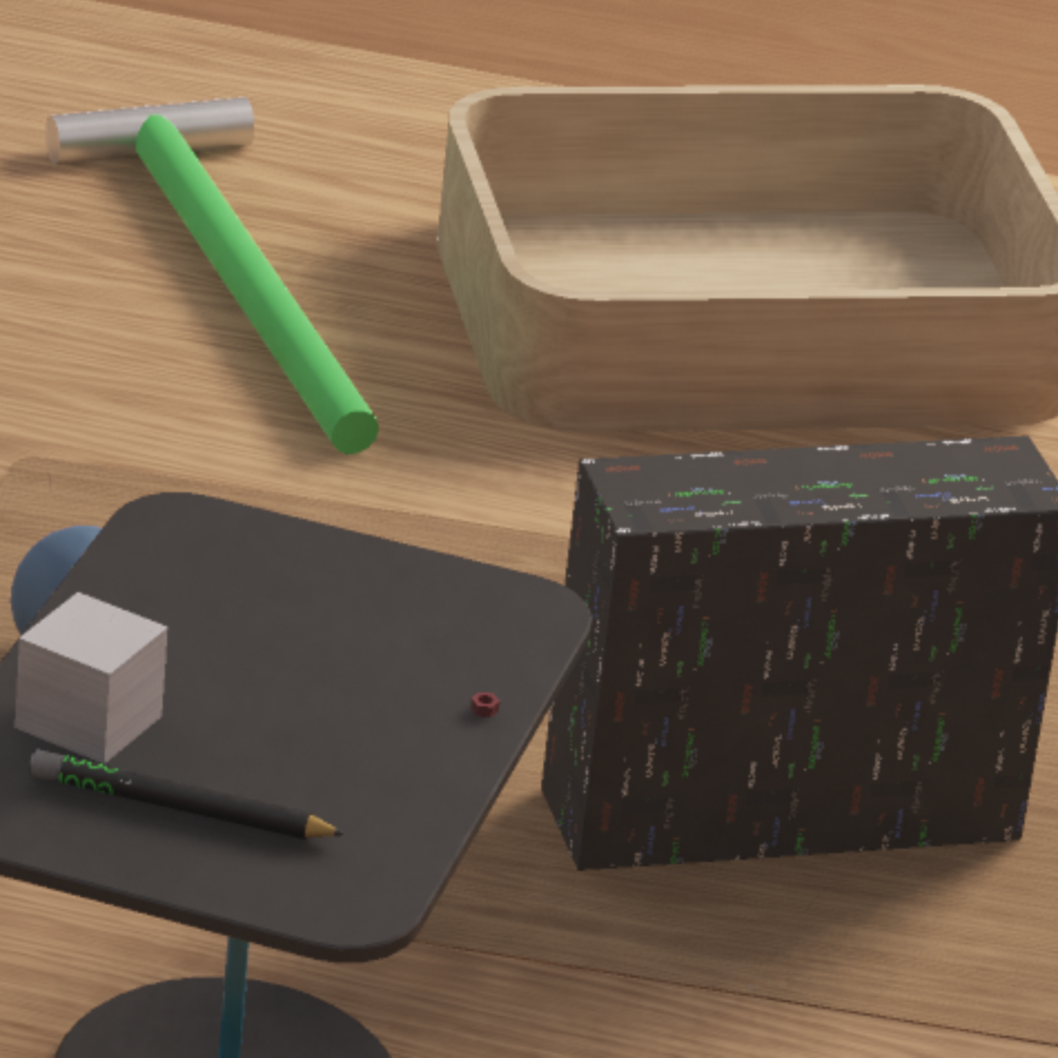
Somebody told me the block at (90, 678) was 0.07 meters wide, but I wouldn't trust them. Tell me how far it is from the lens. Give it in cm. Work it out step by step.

Physical size ≈ 6.2 cm
Endpoints: (18, 649), (162, 705)
Size in pixels = √((162 - 18)² + (705 - 649)²) = 155 px
Focal length ≈ 5270 px
Distance = focal length · physical size / size in pixels = 5270 · 6.2 / 155 = 210.8 cm
